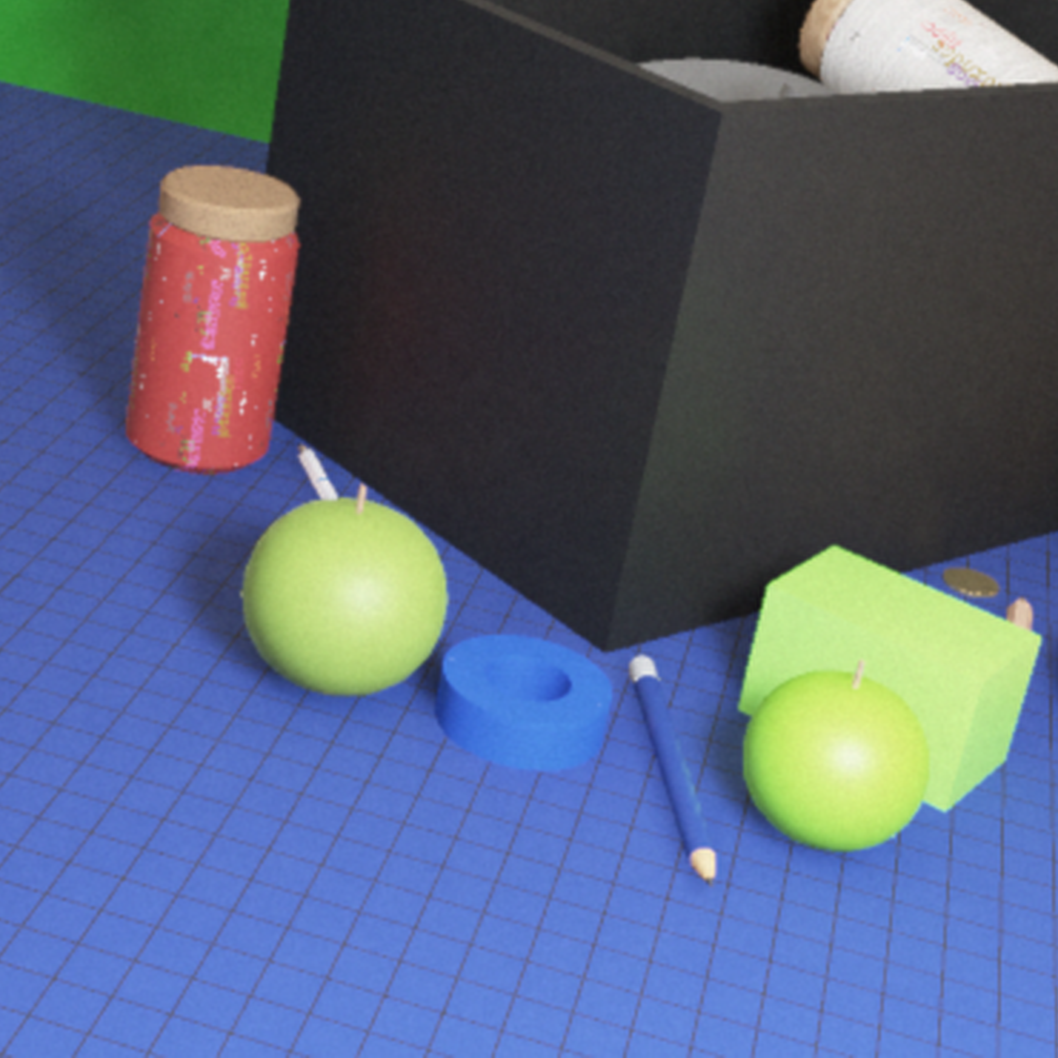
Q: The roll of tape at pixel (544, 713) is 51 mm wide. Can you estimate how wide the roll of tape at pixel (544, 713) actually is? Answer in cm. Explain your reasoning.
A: Actual size: about 5.1 cm (given)
Answer: 5.1 cm
